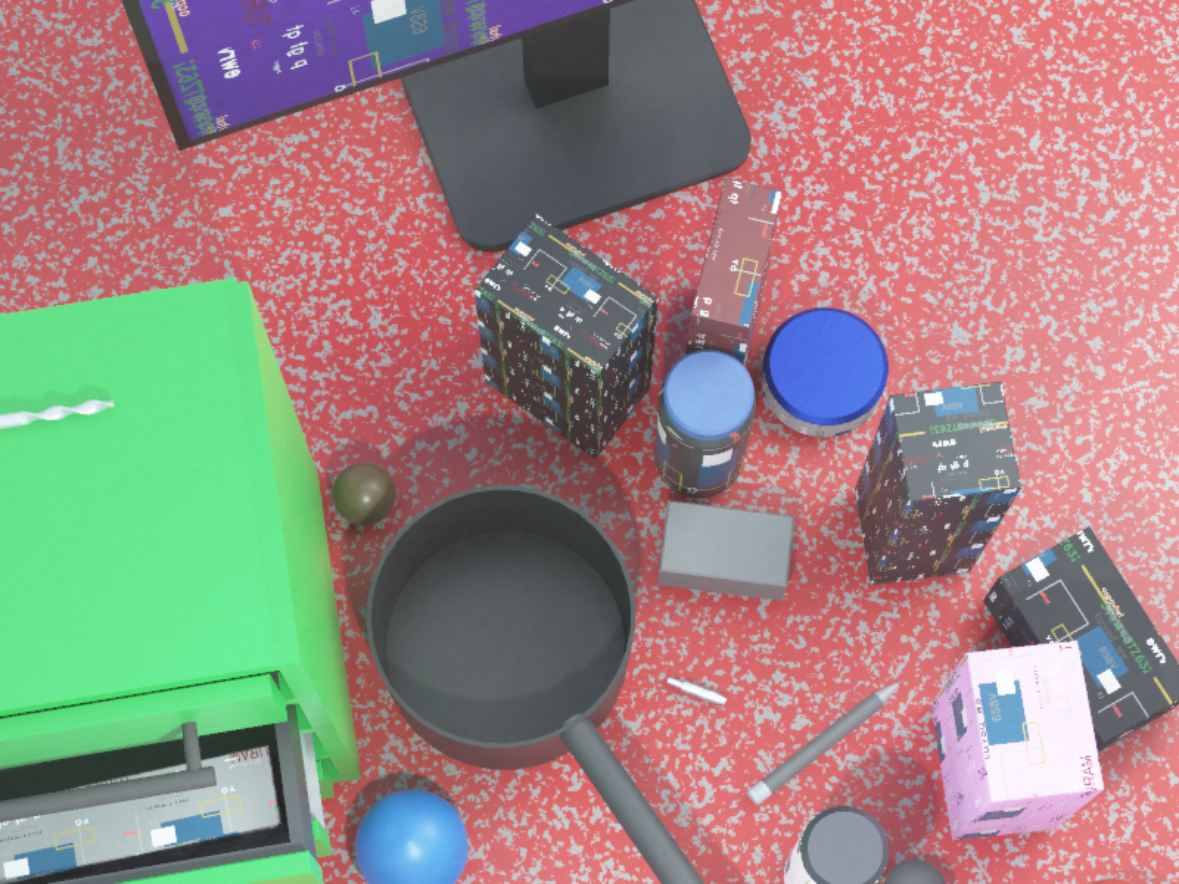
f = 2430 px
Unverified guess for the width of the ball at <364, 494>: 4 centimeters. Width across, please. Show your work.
Distance from the camera ≈ 161.8 cm
Edge pixels: (341, 515), (385, 471)
Span in the image = √((385 - 341)² + (515 - 471)²) = 62 px
Physical span = distance from the camera × span in the image / focal length = 161.8 × 62 / 2430 = 4.1 cm
